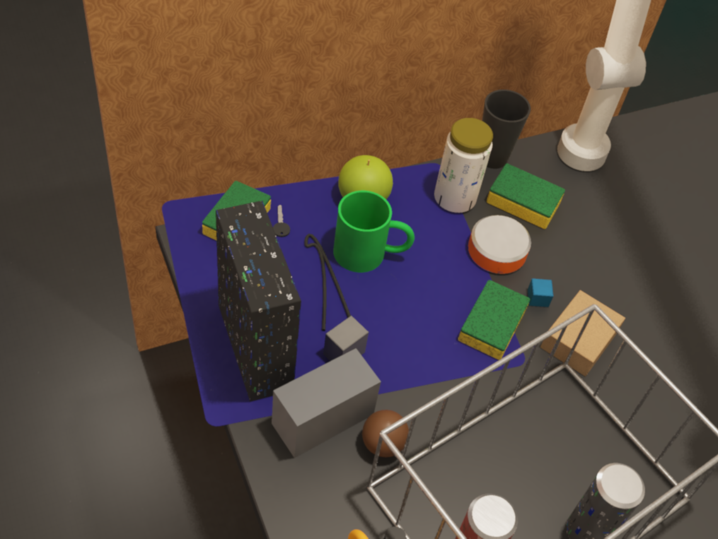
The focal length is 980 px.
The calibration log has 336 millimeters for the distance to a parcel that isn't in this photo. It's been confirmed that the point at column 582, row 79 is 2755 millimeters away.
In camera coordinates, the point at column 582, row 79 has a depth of 2755 millimeters.
